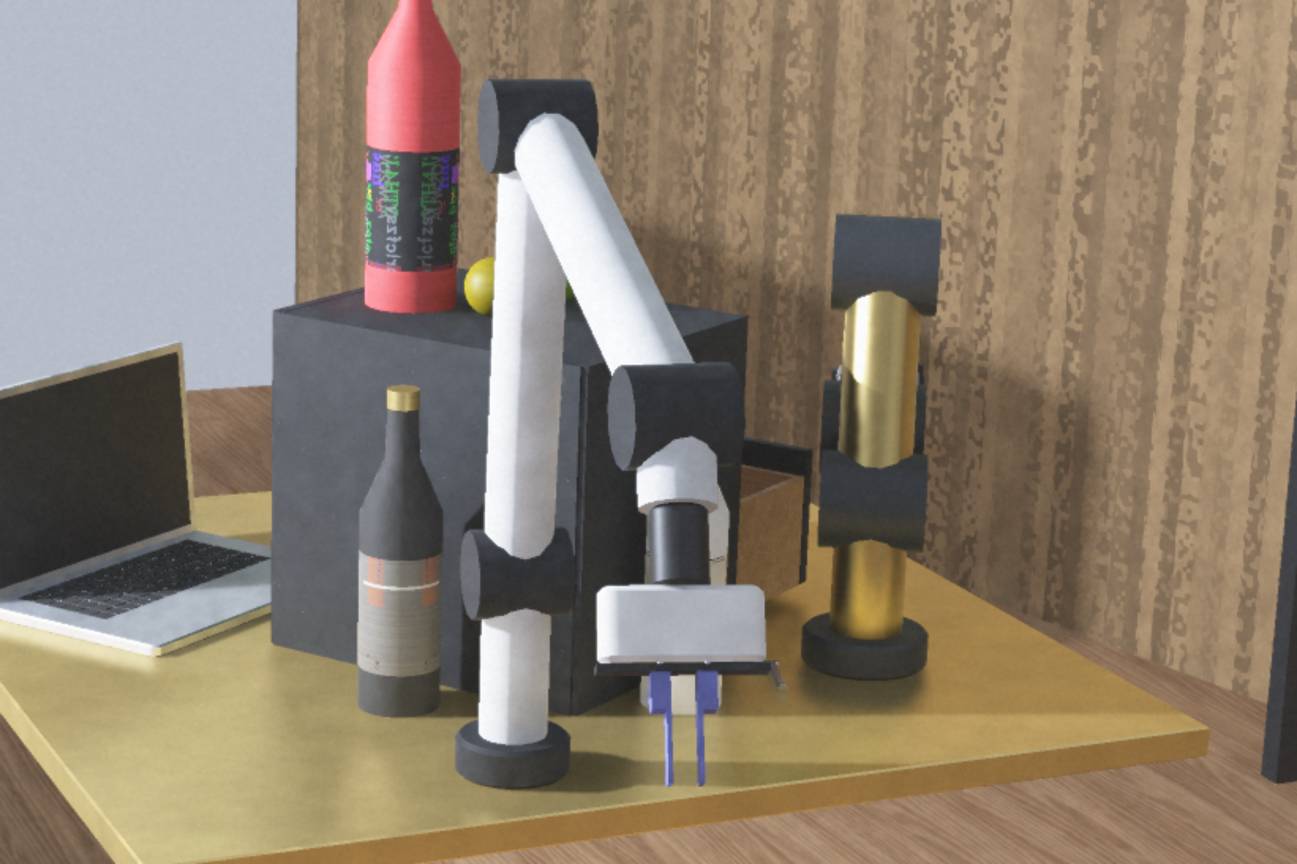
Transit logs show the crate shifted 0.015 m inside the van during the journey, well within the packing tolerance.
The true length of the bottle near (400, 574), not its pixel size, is 0.31 m.
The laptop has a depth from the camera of 3.31 m.
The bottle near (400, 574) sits 2.88 m from the camera.
